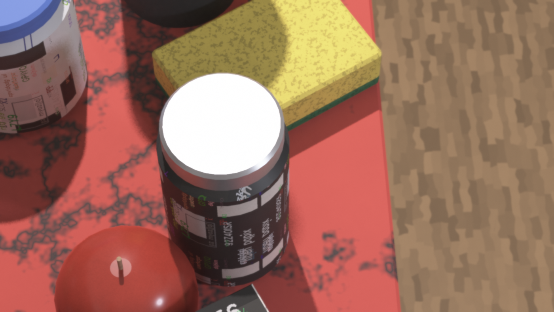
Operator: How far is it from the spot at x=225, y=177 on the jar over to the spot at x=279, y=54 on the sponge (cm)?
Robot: 16.3
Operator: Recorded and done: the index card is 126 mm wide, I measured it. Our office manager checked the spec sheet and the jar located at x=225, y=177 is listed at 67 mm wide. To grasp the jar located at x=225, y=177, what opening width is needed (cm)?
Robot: 6.7
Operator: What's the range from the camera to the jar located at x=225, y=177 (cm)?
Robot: 74.5
